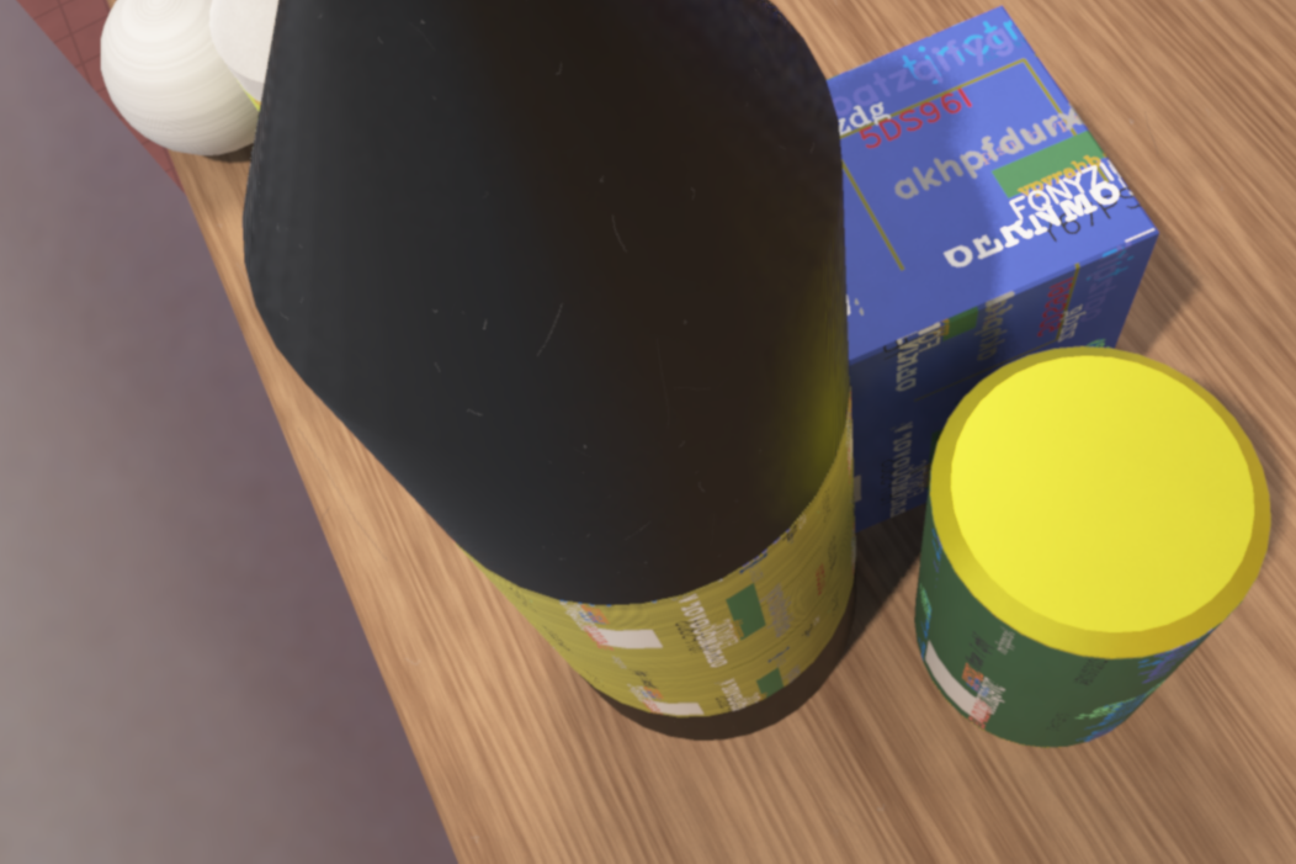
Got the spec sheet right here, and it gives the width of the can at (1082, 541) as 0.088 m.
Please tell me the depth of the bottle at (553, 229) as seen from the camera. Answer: 0.215 m
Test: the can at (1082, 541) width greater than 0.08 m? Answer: Yes
